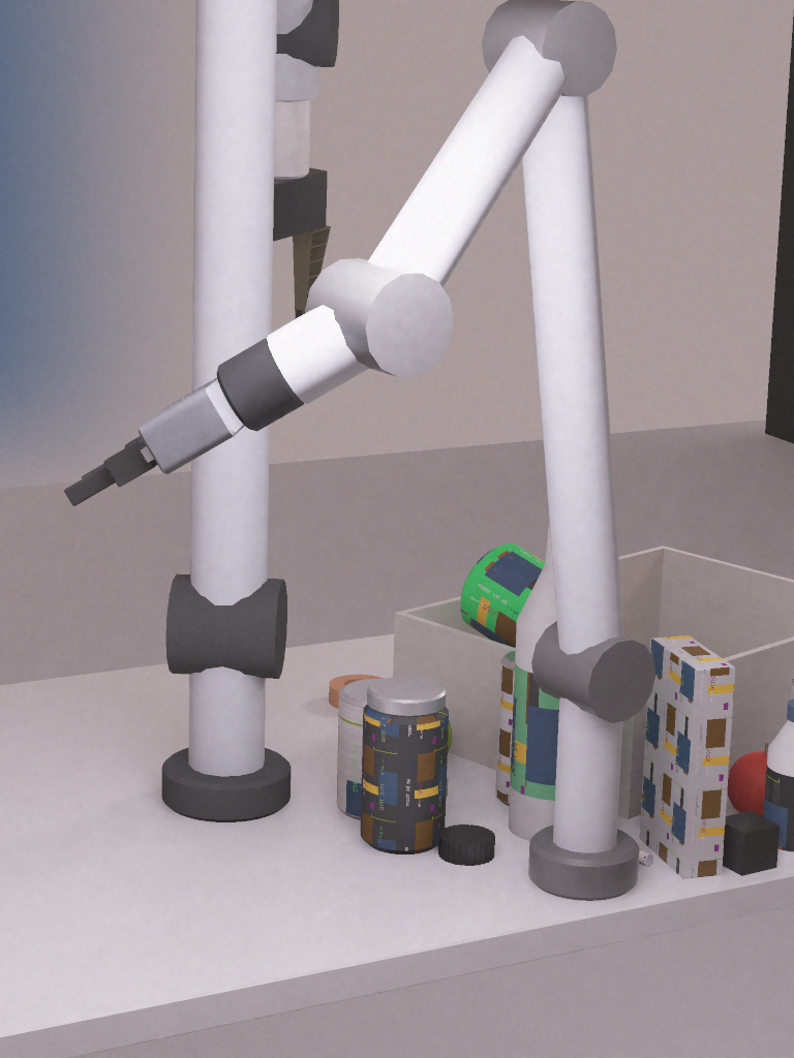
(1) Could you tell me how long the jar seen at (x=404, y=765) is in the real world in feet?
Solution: 0.5
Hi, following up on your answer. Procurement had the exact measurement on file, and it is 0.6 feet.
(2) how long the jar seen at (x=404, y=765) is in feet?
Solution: 0.6
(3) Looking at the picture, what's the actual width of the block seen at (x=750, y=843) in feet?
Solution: 0.2
